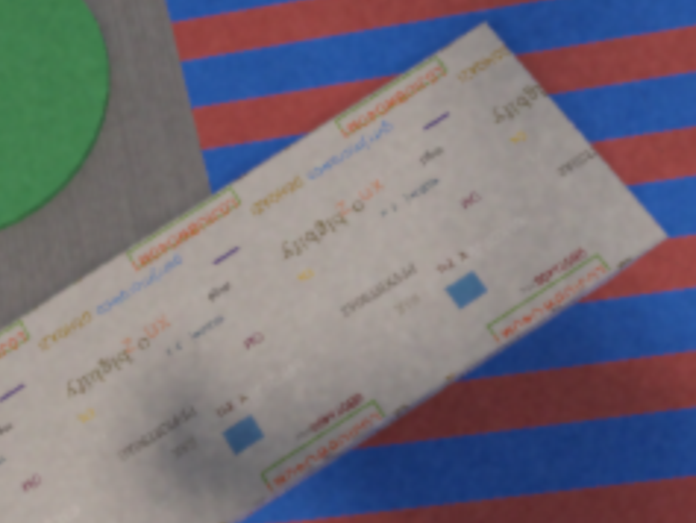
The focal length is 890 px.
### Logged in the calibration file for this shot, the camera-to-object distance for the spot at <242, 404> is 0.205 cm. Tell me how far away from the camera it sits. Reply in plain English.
0.205 cm can't be right. It looks like about 0.205m.

